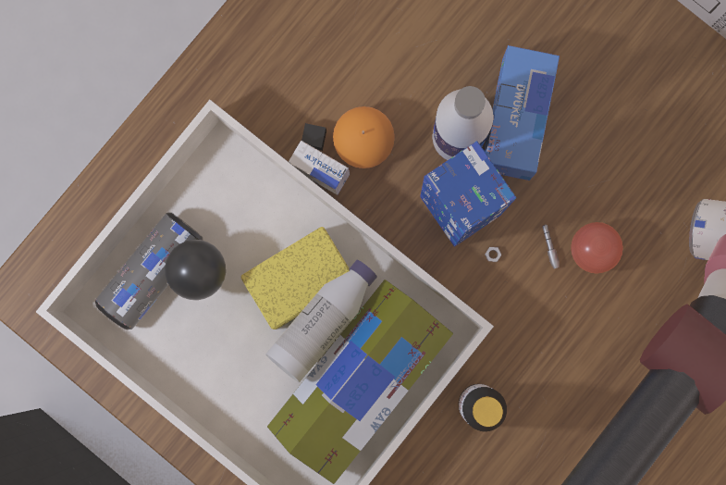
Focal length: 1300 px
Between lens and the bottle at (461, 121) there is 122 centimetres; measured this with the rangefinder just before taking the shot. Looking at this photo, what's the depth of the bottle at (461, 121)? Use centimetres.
122 centimetres
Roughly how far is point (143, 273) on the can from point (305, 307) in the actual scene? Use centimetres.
17 centimetres
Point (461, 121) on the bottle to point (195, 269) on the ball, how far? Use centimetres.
31 centimetres
